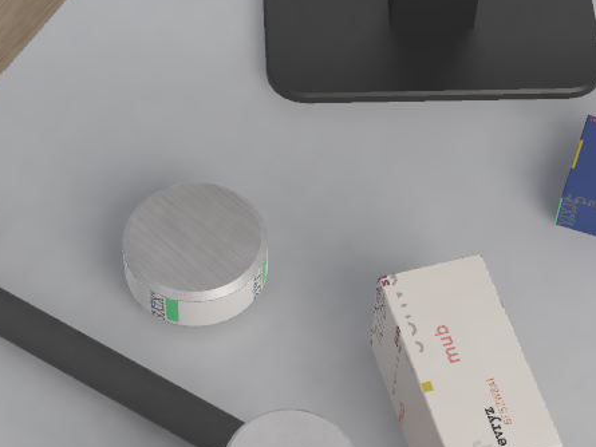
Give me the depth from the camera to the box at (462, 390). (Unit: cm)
About 90.3 cm

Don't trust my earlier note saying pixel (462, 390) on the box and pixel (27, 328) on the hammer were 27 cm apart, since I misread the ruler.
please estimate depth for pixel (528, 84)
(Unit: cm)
About 110.6 cm

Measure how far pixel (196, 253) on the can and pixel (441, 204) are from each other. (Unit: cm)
About 16.5 cm

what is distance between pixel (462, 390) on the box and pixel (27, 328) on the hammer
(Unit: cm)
About 25.2 cm

